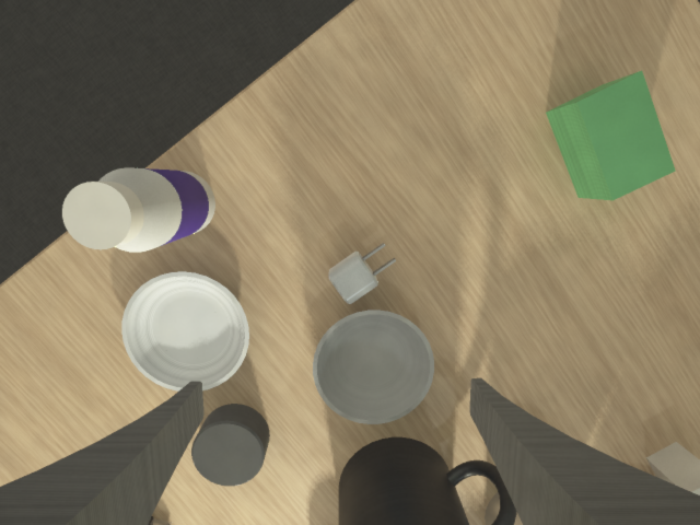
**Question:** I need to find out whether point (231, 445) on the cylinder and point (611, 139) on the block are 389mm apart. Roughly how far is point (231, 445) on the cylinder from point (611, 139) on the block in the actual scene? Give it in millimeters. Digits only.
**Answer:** 314

